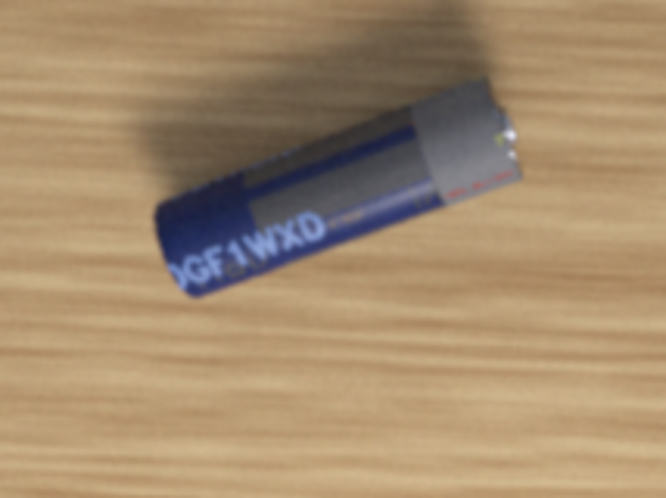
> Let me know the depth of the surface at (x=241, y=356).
10.5 inches
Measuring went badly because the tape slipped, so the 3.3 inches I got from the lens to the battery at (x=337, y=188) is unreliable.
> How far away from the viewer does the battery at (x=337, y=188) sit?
9.1 inches
